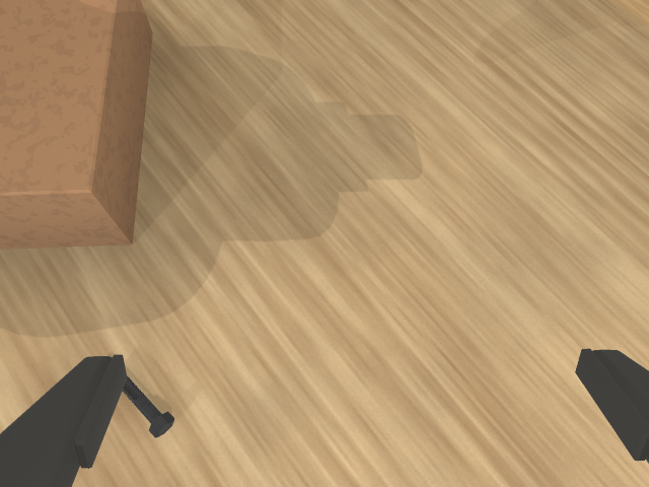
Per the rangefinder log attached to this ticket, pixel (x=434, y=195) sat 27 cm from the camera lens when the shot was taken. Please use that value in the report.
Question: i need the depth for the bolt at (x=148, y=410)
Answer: 22.2 cm.

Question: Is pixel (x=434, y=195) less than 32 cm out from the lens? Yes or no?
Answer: Yes.

